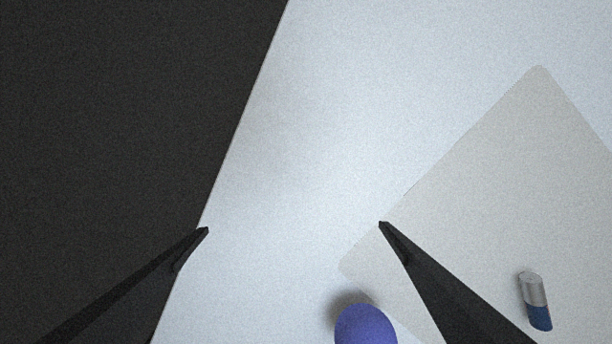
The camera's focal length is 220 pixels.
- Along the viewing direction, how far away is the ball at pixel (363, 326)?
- The distance between the lens and the ball at pixel (363, 326) is 22.1cm.
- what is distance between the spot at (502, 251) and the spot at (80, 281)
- Measured in 3D, the distance from the spot at (502, 251) to the spot at (80, 281) is 155.8cm.
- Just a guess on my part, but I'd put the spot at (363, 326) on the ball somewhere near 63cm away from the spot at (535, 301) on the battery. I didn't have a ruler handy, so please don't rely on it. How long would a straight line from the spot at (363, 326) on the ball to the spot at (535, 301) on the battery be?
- Measured point to point, the spot at (363, 326) on the ball and the spot at (535, 301) on the battery are 22.1cm apart.
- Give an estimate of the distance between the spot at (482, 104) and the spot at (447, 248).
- The spot at (482, 104) and the spot at (447, 248) are 17.1cm apart.
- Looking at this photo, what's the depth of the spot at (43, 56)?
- The scene depth at the spot at (43, 56) is 88.3cm.
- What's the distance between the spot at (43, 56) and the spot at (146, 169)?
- Between the spot at (43, 56) and the spot at (146, 169), the distance is 57.8cm.
